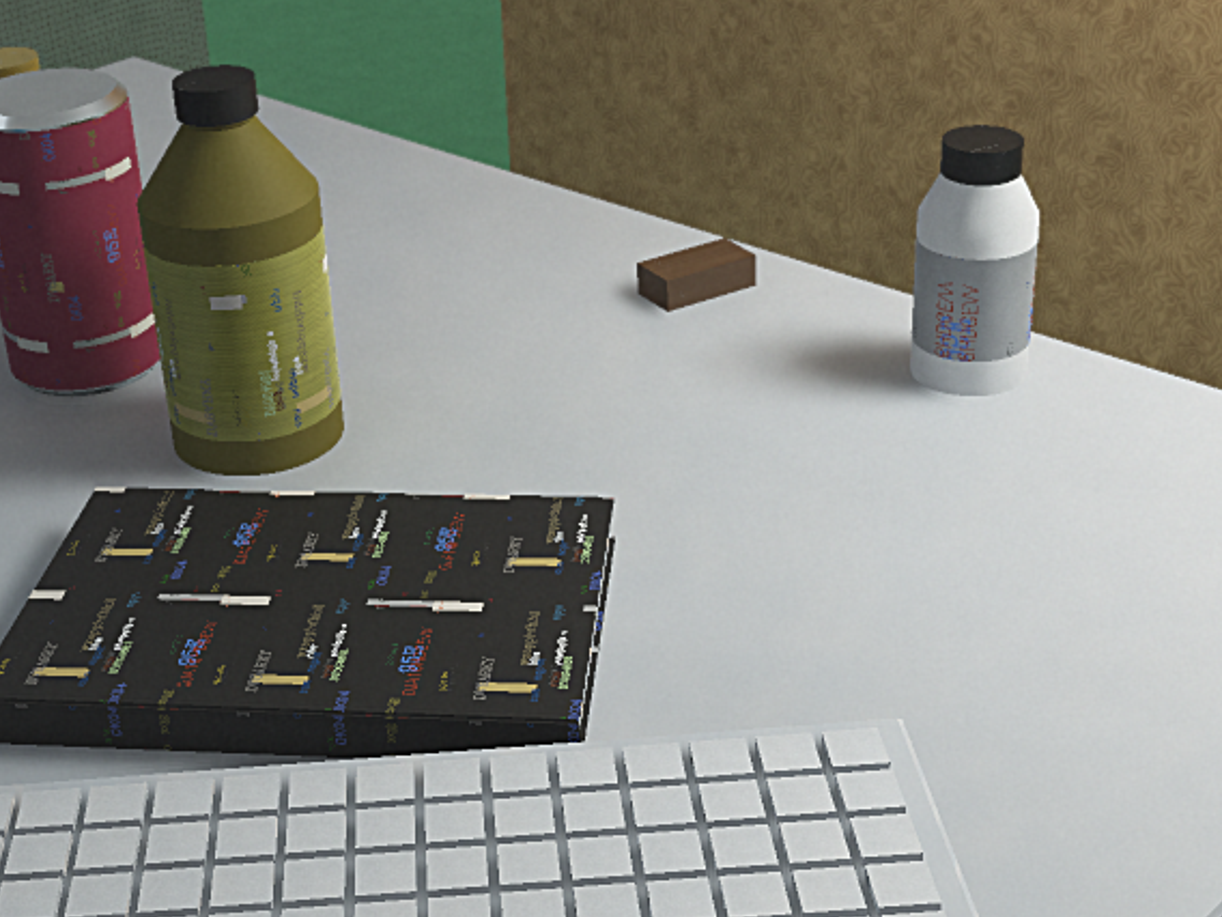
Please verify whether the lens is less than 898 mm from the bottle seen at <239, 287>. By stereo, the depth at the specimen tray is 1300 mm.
Yes

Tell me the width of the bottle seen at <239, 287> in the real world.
65 mm

